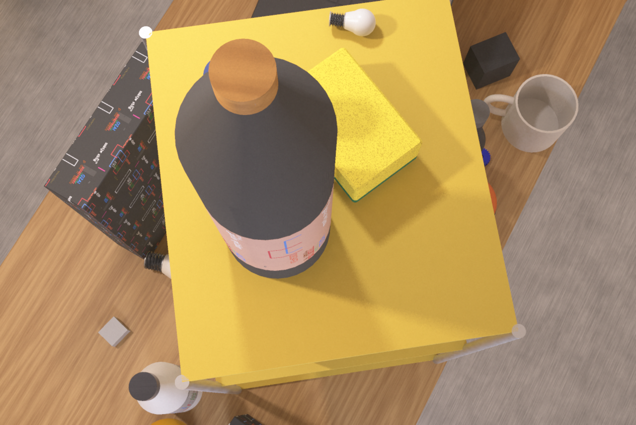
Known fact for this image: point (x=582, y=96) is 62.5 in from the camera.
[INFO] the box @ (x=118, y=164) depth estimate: 26 in.
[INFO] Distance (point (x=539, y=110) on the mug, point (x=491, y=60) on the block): 3.6 in.
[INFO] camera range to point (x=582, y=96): 62.5 in.
